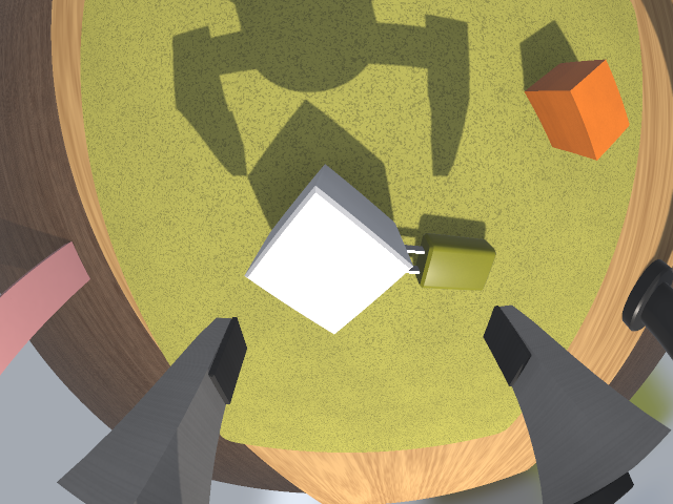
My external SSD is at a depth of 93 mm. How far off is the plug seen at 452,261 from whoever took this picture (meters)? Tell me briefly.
The distance from the camera to the plug seen at 452,261 is 0.136 m.
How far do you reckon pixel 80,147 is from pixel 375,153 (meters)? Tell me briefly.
Taking depth into account, pixel 80,147 and pixel 375,153 are 0.206 m apart.
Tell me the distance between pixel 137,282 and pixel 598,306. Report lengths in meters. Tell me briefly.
In the real scene, pixel 137,282 and pixel 598,306 are separated by 0.416 m, point to point.
